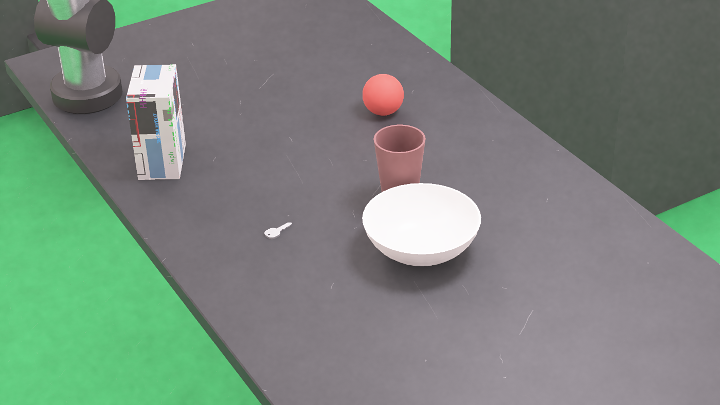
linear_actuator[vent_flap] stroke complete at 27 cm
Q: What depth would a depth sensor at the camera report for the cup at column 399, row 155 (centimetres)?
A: Maybe 199cm.
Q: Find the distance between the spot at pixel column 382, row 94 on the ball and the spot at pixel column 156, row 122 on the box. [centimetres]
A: About 39cm, straight-line.
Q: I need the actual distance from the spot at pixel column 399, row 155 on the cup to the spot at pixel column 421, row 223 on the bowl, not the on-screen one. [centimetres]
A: Straight line: 11cm.
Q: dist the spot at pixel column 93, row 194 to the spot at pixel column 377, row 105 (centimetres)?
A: It's about 133cm.
